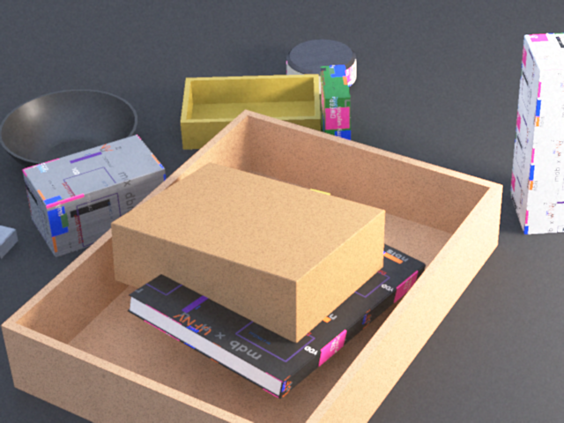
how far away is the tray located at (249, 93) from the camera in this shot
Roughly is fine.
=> roughly 1.53 m
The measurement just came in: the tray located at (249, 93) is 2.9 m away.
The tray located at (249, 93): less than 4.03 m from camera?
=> yep
